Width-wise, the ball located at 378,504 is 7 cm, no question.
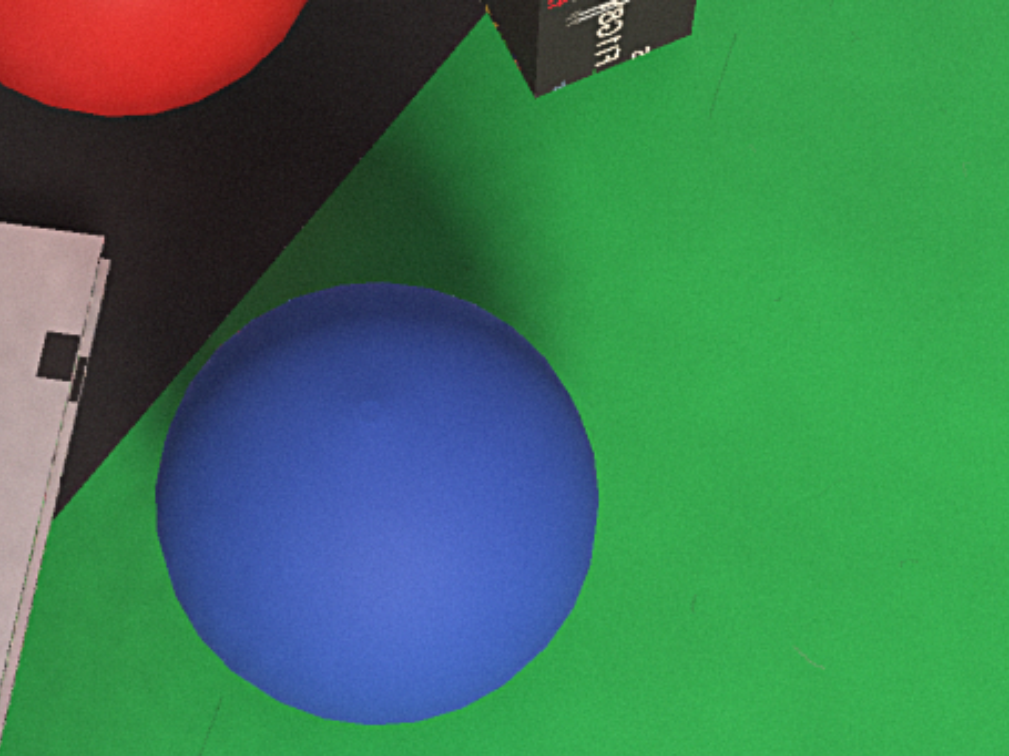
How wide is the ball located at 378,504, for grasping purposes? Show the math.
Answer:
True span ≈ 7.0 cm, as given
There's nothing to calculate: the width is 7.0 cm.
